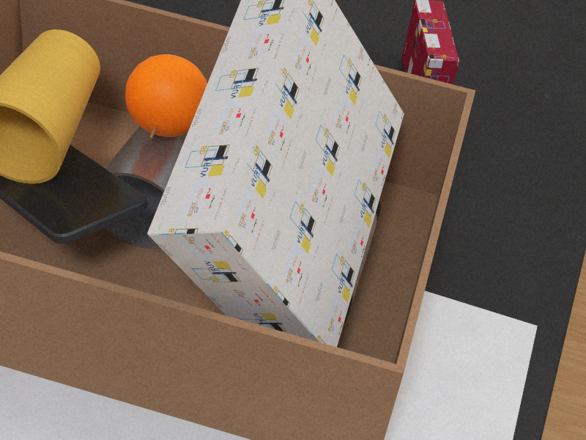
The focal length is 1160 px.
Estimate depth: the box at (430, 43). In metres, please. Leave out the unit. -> 1.06
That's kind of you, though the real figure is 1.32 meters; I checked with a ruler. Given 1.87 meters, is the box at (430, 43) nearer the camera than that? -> yes
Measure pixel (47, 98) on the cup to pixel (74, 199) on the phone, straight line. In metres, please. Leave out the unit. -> 0.09
